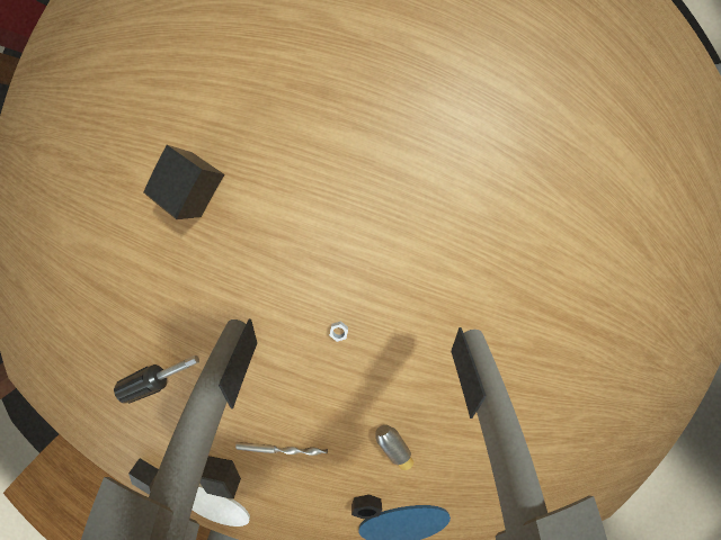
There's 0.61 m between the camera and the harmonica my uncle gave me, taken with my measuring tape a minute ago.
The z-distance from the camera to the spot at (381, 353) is 0.166 m.
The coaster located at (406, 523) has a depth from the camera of 0.211 m.
